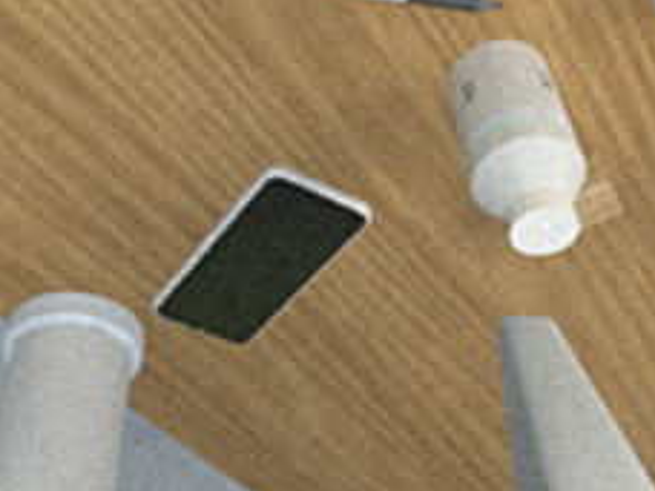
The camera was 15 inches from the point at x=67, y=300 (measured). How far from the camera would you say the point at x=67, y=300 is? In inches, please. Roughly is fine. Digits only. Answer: 15
